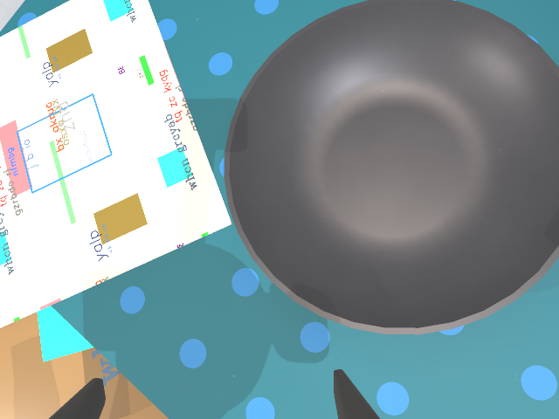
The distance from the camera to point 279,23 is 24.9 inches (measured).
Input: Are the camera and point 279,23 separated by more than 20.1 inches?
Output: yes
